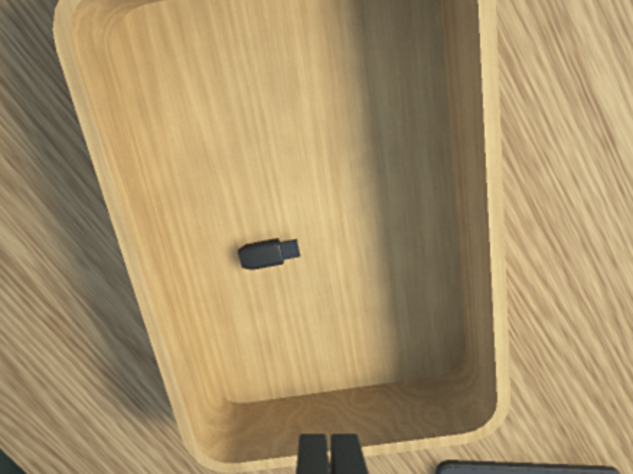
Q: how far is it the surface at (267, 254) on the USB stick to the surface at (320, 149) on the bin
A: 7.6 centimeters
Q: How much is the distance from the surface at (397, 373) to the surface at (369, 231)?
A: 11.4 centimeters
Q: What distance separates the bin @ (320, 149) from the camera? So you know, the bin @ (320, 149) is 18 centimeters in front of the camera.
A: 18 centimeters
